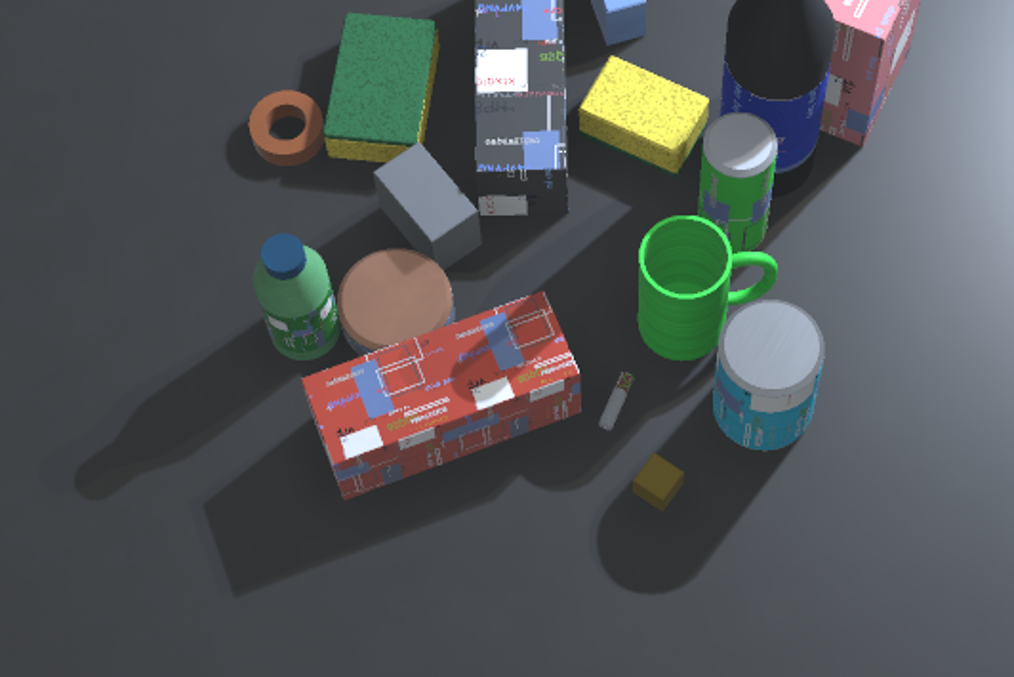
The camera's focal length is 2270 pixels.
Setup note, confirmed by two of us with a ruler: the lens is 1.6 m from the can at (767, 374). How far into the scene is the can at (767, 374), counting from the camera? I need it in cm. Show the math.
Depth = 160.0 cm (from the question)
No estimate is needed, so the answer is 160.0 cm.
